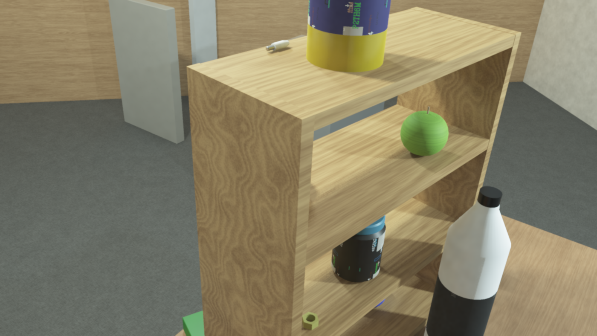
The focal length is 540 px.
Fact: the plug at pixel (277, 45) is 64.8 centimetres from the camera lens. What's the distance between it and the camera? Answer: 64.8 centimetres
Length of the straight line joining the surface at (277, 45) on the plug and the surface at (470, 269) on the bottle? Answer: Approximately 42.1 centimetres
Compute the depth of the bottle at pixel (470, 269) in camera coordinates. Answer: Approximately 77.6 centimetres
